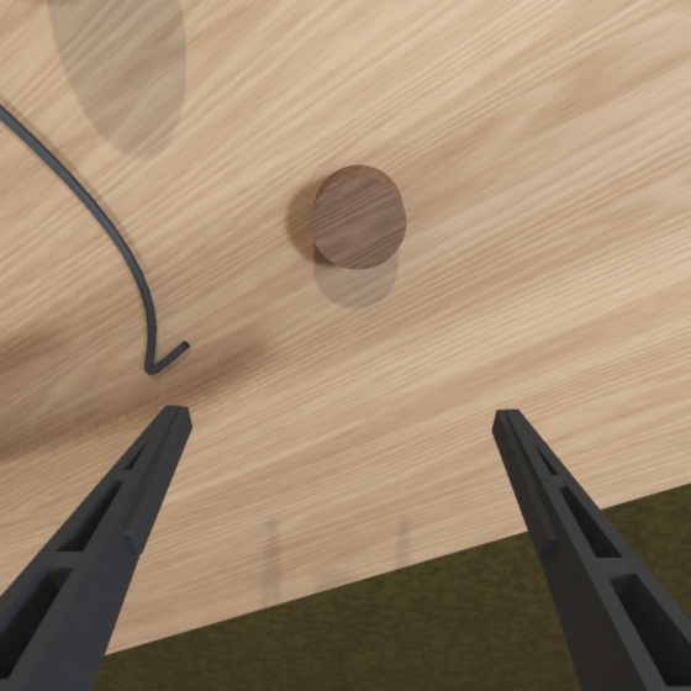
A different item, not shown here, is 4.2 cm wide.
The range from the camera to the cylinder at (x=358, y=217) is 22.2 cm.
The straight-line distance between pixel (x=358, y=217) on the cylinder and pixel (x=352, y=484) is 22.8 cm.
